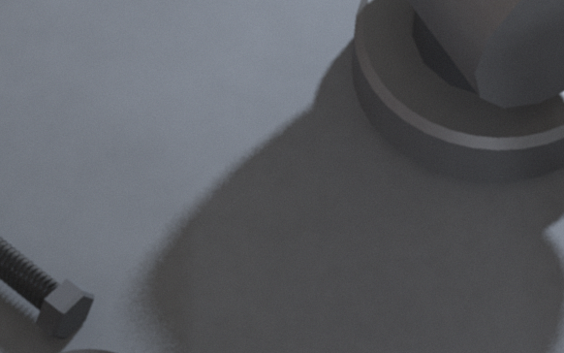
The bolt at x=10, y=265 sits 106.9 cm from the camera.
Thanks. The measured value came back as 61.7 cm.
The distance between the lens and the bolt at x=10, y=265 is 61.7 cm.
